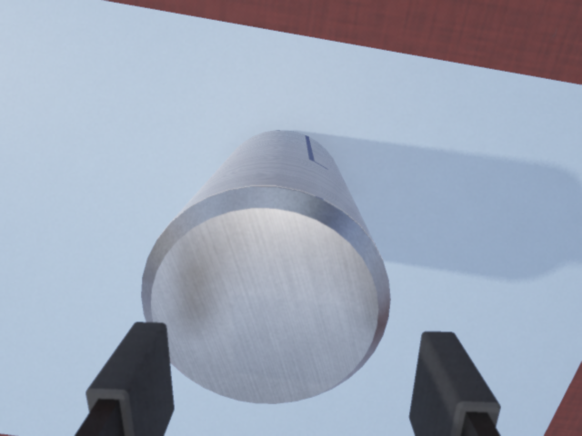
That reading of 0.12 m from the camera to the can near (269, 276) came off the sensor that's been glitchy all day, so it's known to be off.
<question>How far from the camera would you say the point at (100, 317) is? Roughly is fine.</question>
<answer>I'd estimate 0.24 m.</answer>
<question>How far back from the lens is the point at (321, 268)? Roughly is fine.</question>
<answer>The depth is 0.09 m.</answer>
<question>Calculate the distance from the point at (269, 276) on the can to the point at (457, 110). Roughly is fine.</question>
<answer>Somewhere around 0.15 m.</answer>
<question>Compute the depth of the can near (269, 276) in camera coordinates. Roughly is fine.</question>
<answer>0.09 m from the camera.</answer>
